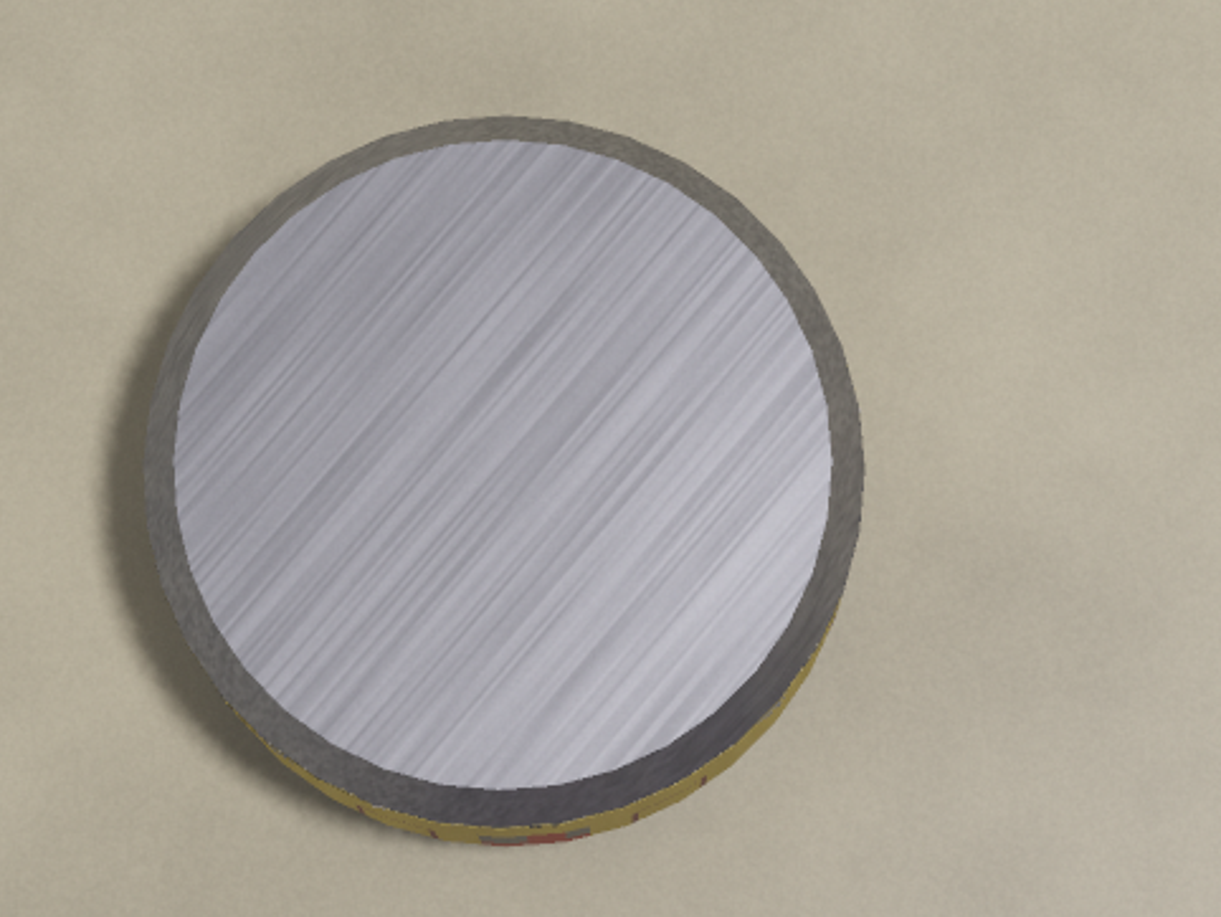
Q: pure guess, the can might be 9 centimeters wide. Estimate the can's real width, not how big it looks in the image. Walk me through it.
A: Depth ~ 52.4 cm
Edge pixels: (251, 222), (762, 733)
Size in pixels = sqrt((762 - 251)**2 + (733 - 222)**2) = 723 px
Focal length ~ 4450 px
Actual size = depth * size in pixels / focal length = 52.4 * 723 / 4450 = 8.5 cm
